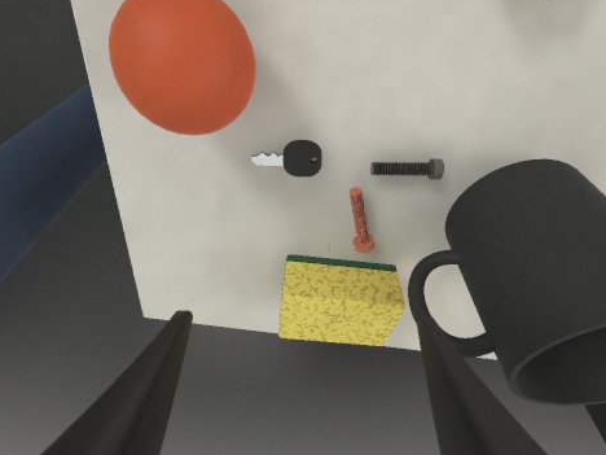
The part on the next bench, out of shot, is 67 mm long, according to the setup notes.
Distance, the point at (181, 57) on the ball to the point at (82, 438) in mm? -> about 112 millimetres
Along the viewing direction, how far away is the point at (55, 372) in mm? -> about 2051 millimetres
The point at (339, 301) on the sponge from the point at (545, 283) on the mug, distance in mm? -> about 121 millimetres
